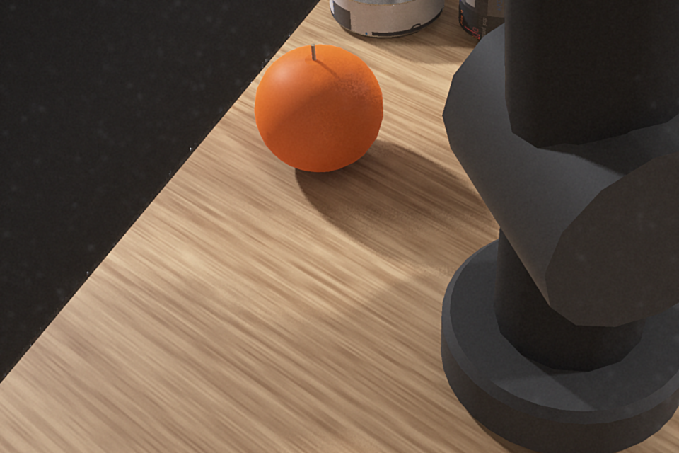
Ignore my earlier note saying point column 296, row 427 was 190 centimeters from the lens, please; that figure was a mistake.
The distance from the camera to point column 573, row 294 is 37 centimeters.
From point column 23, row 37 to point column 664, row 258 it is 27 centimeters.
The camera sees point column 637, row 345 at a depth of 45 centimeters.
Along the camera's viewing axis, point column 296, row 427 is 47 centimeters out.
